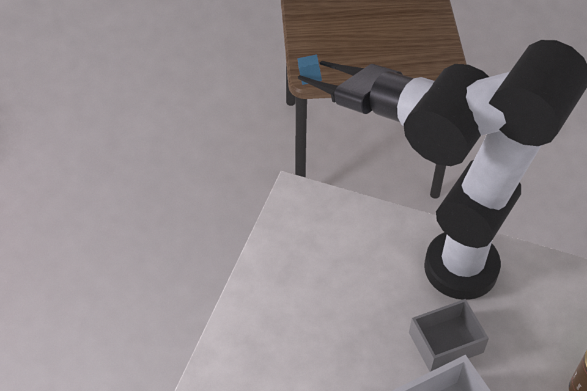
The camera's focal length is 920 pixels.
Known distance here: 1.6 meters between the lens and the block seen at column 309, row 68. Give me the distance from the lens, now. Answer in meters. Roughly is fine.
1.6 meters
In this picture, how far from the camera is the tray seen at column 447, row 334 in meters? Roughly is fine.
about 1.7 meters
